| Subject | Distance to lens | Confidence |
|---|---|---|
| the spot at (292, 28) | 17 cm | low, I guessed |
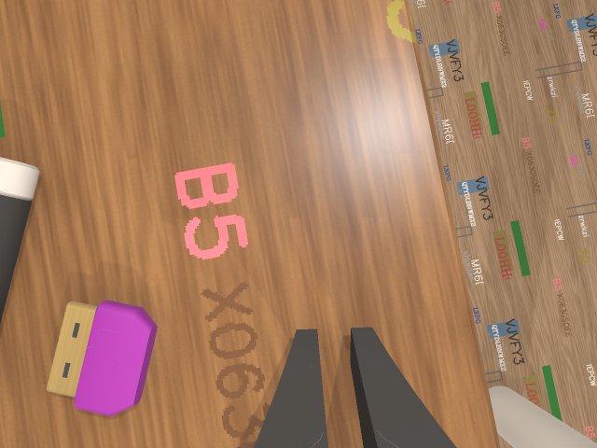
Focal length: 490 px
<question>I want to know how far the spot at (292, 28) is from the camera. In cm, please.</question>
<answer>16.6 cm</answer>
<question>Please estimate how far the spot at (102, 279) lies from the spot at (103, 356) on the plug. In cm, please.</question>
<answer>2.5 cm</answer>
